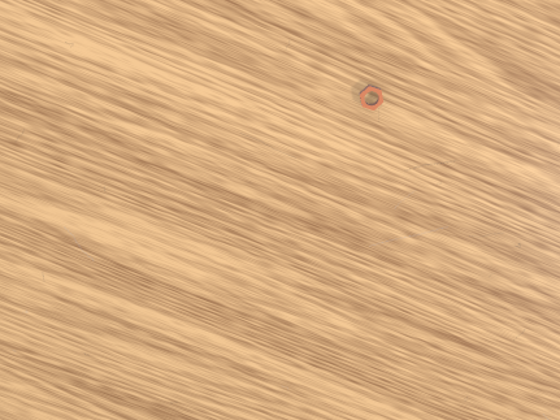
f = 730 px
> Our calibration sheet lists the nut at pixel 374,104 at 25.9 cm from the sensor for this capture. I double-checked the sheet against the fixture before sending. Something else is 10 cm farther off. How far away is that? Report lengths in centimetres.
35.9 cm
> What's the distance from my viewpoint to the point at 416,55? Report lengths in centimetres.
25.7 cm
